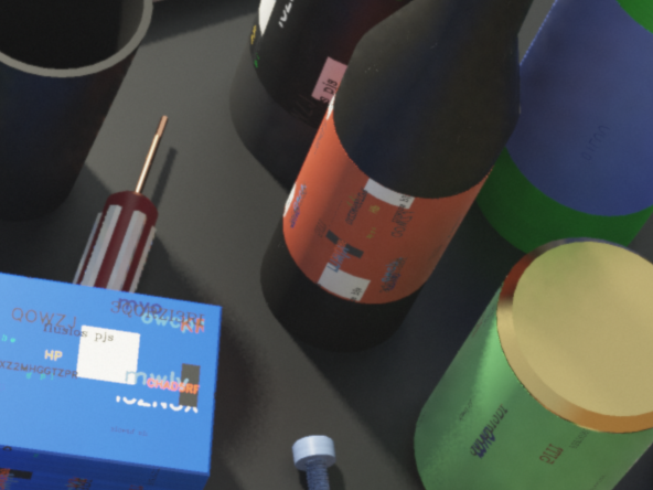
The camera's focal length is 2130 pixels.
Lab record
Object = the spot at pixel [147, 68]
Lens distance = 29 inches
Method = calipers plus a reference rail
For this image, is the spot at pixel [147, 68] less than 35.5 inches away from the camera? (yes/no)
yes
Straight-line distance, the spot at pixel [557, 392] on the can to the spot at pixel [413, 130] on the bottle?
3.3 inches
